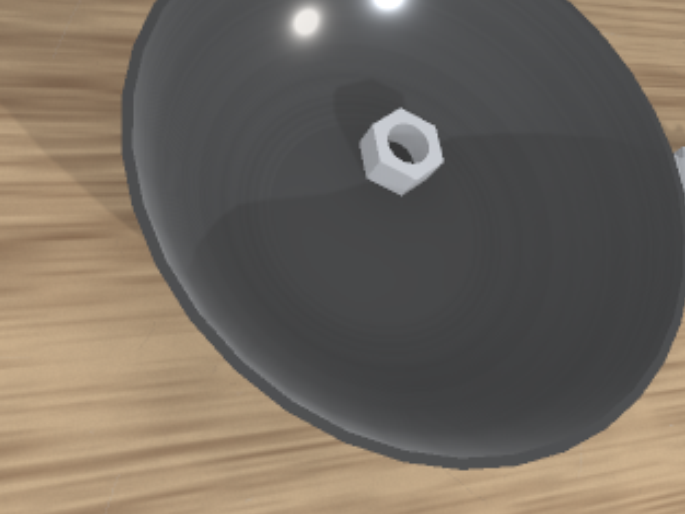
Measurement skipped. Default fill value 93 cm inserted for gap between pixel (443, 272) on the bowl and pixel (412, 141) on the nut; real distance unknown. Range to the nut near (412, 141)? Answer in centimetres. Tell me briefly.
29.8 cm.

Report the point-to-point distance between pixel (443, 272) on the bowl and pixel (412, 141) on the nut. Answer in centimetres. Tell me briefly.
Just about 5.1 cm.

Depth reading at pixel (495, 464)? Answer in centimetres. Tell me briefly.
Estimated at 21.1 cm.

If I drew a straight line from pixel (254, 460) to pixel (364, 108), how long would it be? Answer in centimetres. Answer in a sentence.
The distance is about 13.6 cm.

